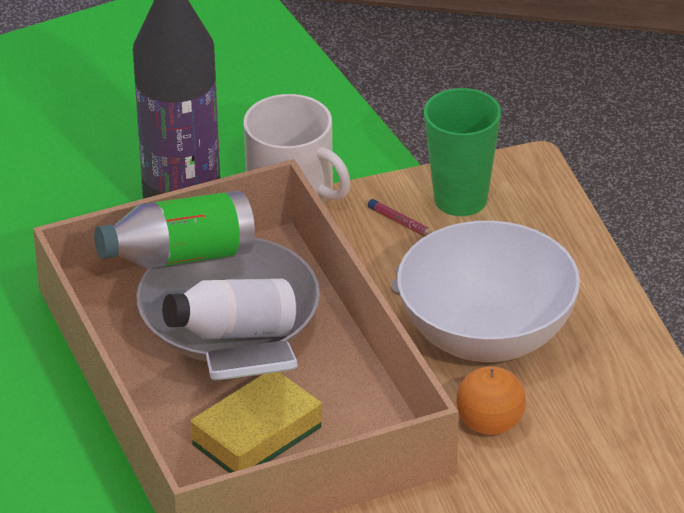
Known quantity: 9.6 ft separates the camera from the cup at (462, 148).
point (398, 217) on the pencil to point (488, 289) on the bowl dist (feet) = 0.4
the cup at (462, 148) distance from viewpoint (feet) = 9.6
